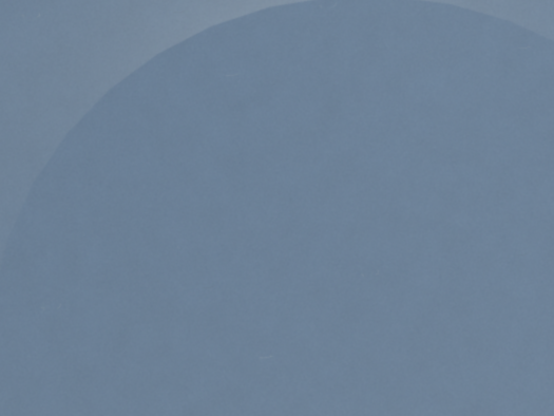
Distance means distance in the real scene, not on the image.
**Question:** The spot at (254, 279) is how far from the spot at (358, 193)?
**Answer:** 0.027 metres

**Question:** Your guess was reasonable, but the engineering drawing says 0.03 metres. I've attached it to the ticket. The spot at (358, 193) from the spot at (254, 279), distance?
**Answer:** 0.03 metres

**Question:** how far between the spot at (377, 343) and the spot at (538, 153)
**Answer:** 0.058 metres

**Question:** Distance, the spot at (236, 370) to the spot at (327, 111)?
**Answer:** 0.063 metres

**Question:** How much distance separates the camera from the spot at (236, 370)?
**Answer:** 0.304 metres

